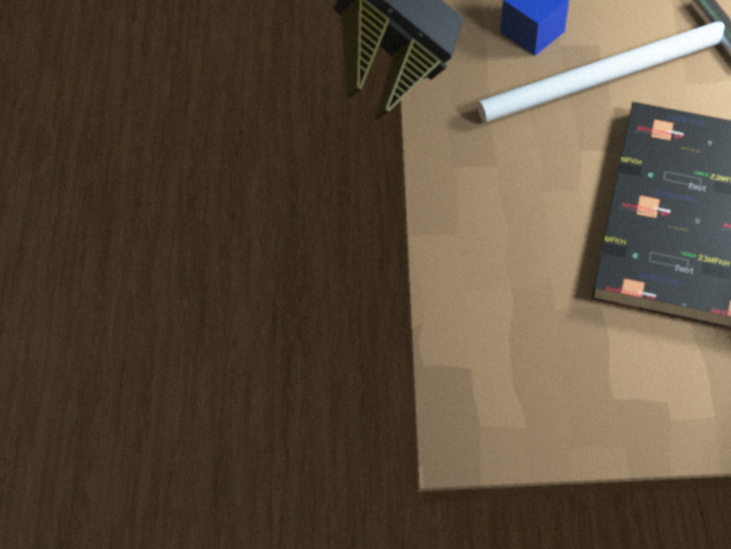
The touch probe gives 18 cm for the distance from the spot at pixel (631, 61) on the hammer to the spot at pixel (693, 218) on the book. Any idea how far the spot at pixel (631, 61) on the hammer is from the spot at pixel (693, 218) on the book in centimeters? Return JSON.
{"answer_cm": 18}
